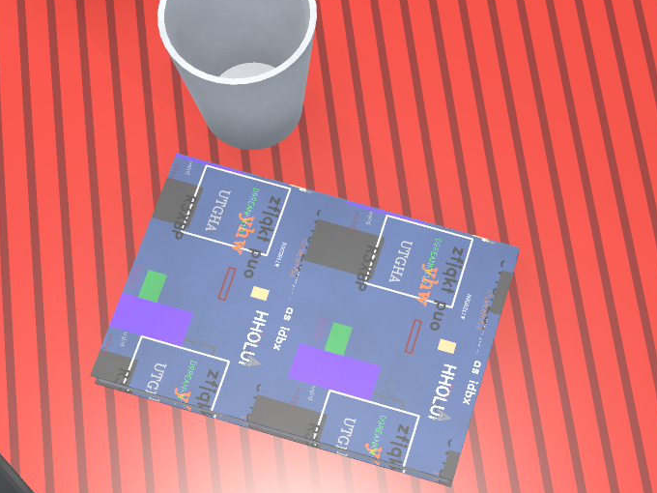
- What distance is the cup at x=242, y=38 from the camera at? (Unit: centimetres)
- Approximately 77.8 cm.
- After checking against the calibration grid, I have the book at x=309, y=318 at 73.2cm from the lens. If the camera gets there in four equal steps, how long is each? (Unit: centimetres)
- 18.3 cm.
